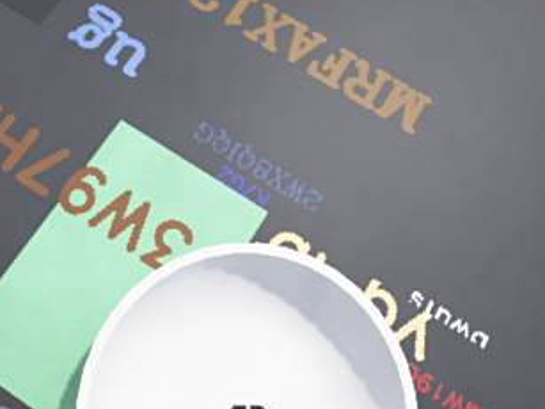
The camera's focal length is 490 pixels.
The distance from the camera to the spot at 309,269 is 154 mm.
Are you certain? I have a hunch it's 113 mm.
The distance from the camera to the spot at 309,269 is 154 mm.
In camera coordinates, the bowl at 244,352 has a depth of 165 mm.
